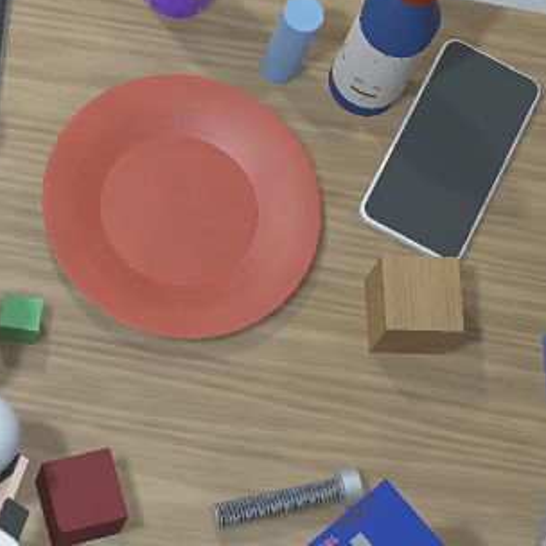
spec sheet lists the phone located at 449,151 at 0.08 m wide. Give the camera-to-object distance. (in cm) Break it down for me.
Actual span ≈ 8.0 cm (your figure)
Edge pixels: (400, 126), (500, 176)
Span in the image = √((500 − 400)² + (176 − 126)²) = 112 px
Focal length ≈ 2180 px
Depth = focal length × actual span ÷ span in the image = 2180 × 8.0 ÷ 112 = 155.7 cm
